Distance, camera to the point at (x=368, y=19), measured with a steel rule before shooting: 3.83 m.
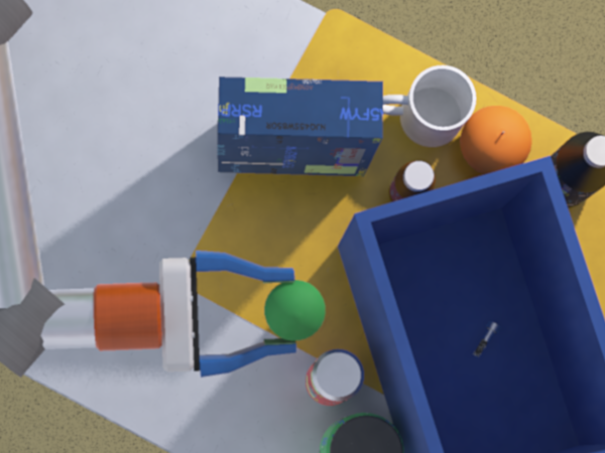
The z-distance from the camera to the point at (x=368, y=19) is 3.83 m.
